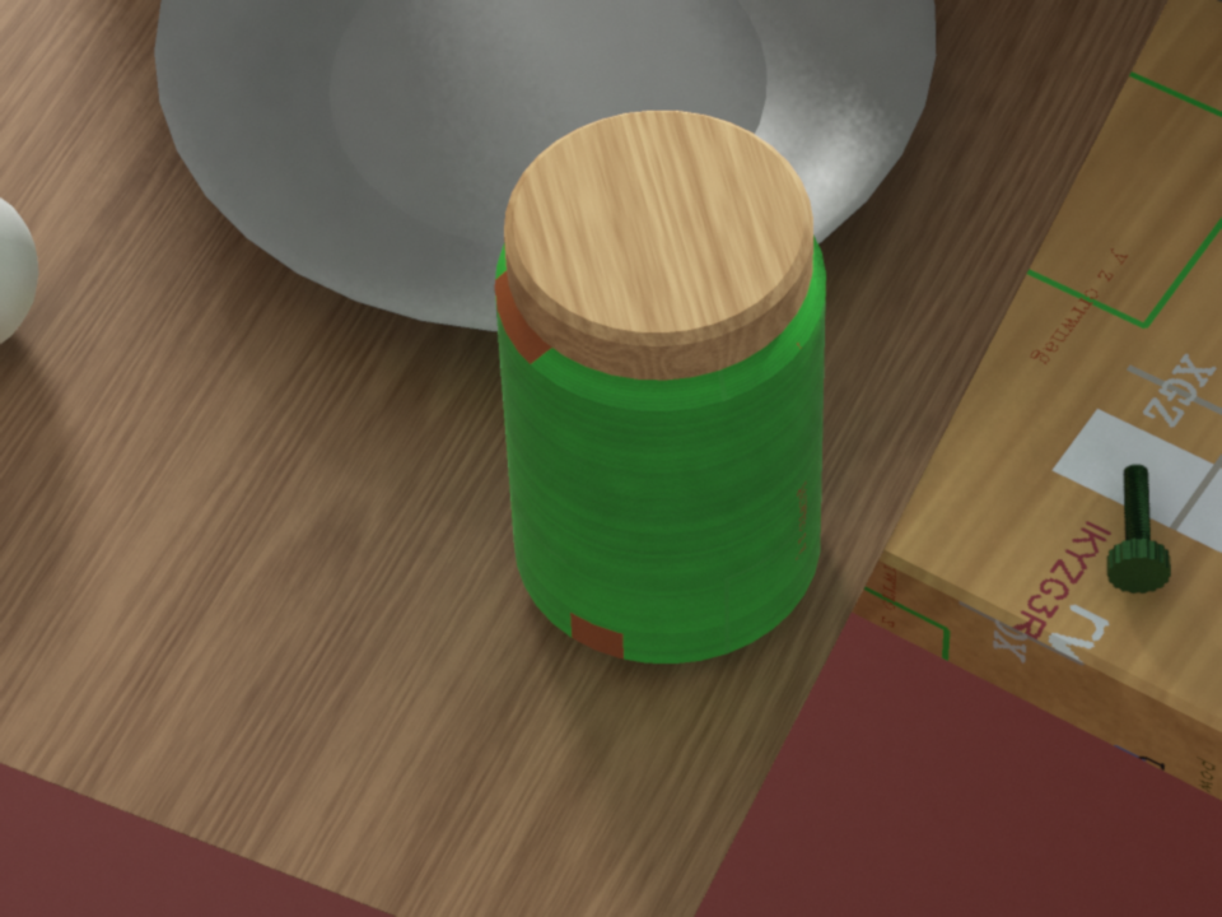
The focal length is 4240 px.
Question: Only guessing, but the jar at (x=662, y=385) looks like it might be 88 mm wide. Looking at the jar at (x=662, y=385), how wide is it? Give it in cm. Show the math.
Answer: Distance from the camera ≈ 90.7 cm
Opposite edges: (502, 387), (822, 387)
Span in pixels = 822 − 502 = 320 px
Real span = distance from the camera × span in pixels ÷ focal length = 90.7 × 320 ÷ 4240 = 6.8 cm
